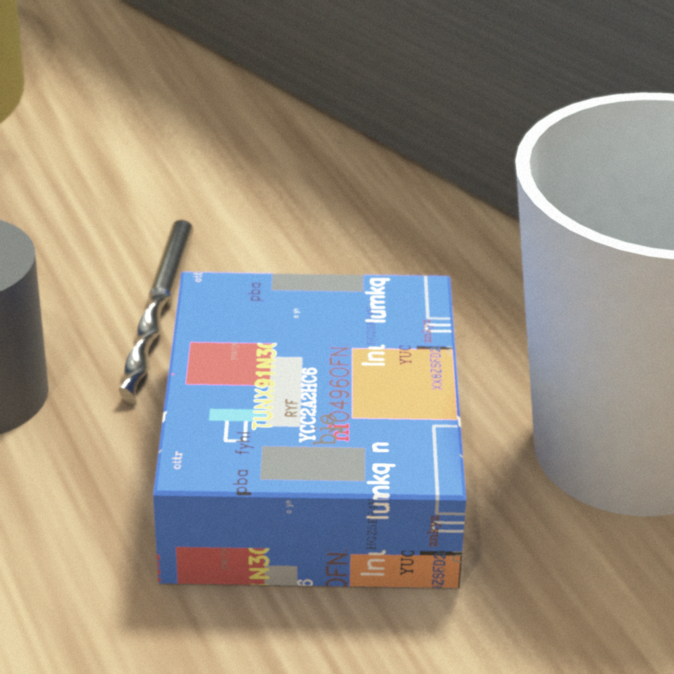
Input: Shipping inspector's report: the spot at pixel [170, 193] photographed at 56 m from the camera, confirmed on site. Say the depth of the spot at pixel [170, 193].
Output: Roughly 56 cm. The 56 m figure must have the wrong number or unit.
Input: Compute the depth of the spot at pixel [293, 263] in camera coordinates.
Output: Maybe 54 cm.
